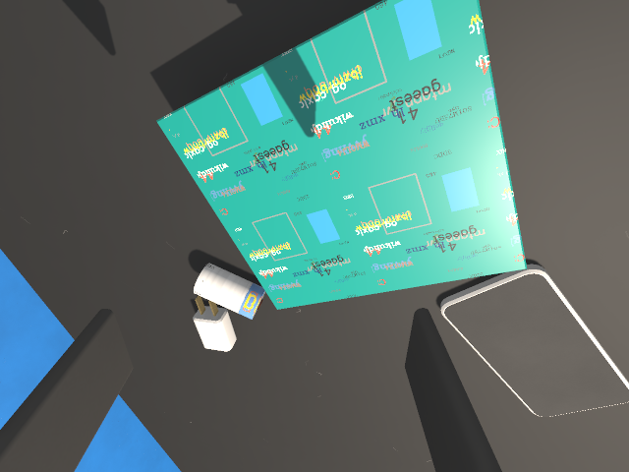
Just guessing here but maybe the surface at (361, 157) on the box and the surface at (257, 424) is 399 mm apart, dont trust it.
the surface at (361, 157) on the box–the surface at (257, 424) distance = 379 mm
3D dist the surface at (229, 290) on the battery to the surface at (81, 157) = 144 mm
